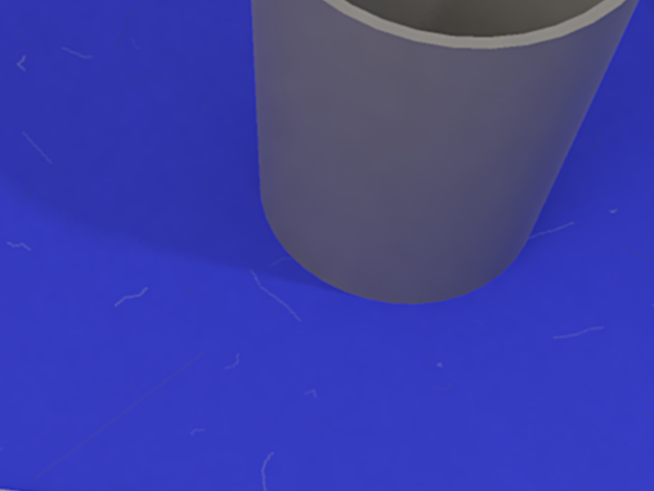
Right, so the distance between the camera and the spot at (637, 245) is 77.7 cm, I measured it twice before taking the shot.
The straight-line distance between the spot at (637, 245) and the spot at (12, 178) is 10.5 cm.
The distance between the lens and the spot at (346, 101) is 71.8 cm.
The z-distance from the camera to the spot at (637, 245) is 77.7 cm.
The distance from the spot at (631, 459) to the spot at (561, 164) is 4.9 cm.
